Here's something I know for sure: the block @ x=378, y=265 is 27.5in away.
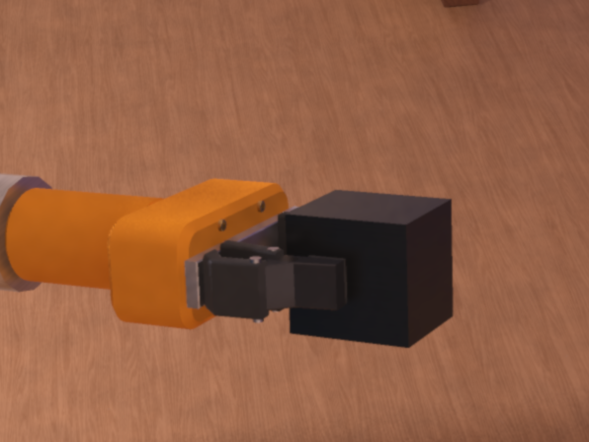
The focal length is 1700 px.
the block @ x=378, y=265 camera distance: 27.5in
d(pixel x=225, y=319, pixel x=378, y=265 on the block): 68.8in
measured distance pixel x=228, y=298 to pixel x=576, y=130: 87.6in
